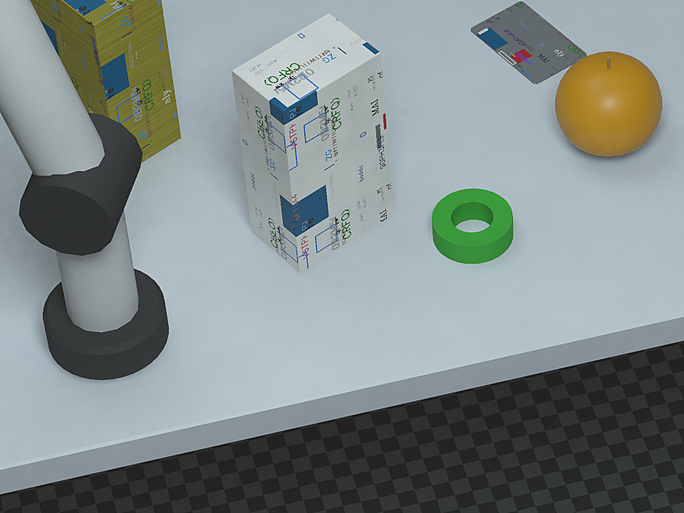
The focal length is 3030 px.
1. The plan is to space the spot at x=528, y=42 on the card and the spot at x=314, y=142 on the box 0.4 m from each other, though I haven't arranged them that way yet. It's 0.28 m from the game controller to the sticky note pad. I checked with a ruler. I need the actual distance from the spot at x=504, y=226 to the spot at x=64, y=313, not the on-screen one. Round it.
0.3 m
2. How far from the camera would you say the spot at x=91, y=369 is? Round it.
2.2 m
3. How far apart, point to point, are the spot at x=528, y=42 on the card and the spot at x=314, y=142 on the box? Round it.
0.3 m
